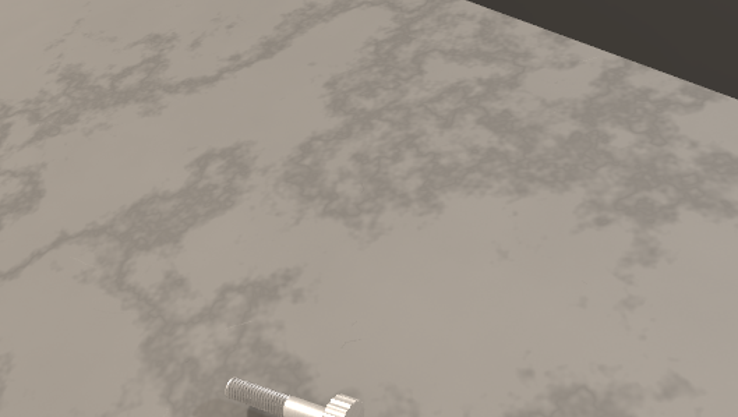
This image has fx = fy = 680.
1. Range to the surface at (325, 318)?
~26.6 cm
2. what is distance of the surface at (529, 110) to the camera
~33.2 cm
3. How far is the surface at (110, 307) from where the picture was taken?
~29.3 cm
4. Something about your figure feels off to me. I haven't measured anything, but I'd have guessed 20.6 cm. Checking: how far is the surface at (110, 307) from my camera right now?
~29.3 cm
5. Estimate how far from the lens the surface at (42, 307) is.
~30.1 cm
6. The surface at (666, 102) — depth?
~31.7 cm
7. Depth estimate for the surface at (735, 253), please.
~25.1 cm
